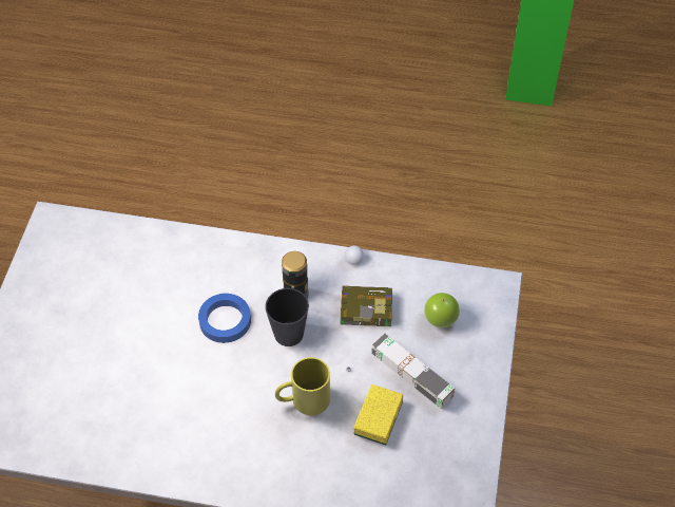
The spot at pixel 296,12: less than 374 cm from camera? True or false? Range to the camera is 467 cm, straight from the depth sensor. false
